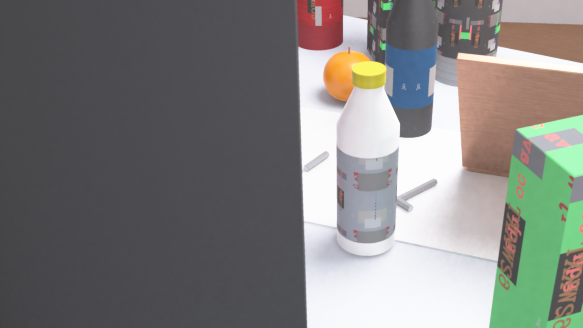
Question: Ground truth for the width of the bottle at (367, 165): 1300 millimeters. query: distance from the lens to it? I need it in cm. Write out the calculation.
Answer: 1300 millimeters can't be right, so I'll go by the picture.
True size ~ 5.6 cm
Edge pixels: (336, 158), (398, 158)
Apparent size = 398 - 336 = 62 px
Focal length ~ 780 px
Distance from the camera = focal length * true size / apparent size = 780 * 5.6 / 62 = 70.5 cm
